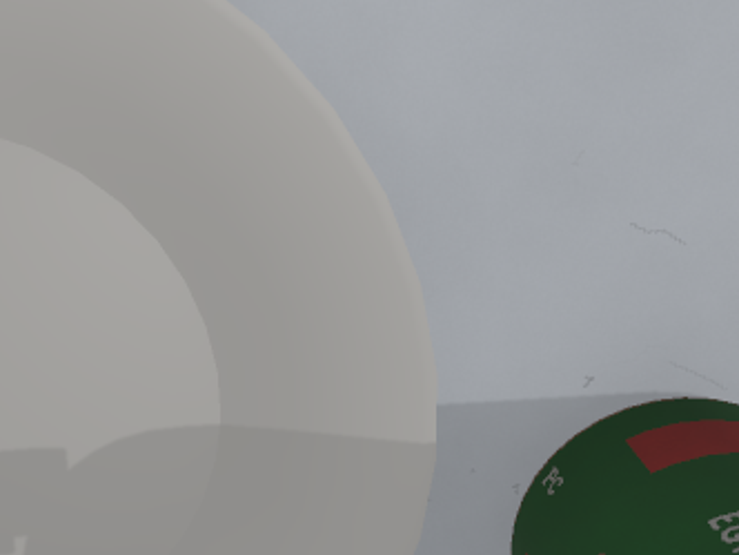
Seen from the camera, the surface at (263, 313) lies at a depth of 20.8 cm.
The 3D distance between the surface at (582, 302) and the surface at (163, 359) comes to 9.5 cm.
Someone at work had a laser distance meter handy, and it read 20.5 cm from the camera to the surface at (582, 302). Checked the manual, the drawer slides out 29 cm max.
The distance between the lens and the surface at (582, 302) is 20.5 cm.
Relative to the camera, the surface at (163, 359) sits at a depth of 19.8 cm.
